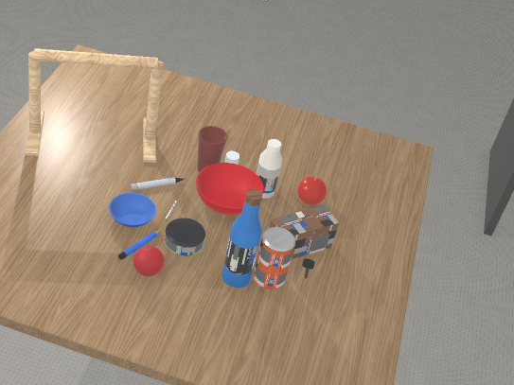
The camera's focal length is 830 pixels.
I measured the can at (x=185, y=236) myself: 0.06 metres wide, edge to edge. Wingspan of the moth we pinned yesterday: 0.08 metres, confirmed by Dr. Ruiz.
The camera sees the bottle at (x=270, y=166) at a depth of 1.34 metres.
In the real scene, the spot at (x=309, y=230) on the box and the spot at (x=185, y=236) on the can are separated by 0.19 metres, point to point.
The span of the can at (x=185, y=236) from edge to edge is 0.06 metres.
